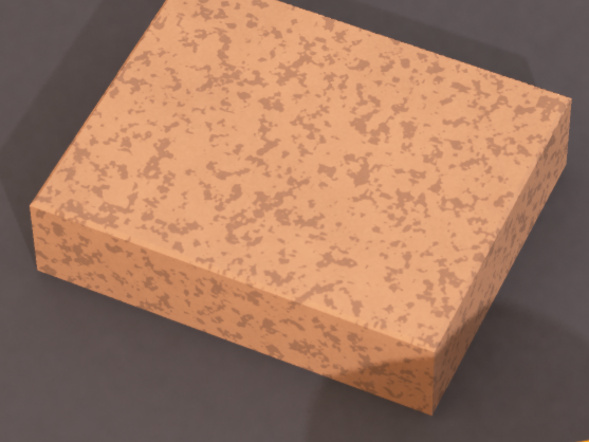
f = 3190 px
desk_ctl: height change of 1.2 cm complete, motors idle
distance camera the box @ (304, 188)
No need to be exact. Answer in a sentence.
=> Relative to the camera, the box @ (304, 188) sits at a depth of 62 cm.
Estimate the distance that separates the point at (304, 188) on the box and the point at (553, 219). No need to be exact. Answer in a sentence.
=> In the real scene, the point at (304, 188) on the box and the point at (553, 219) are separated by 6 cm, point to point.
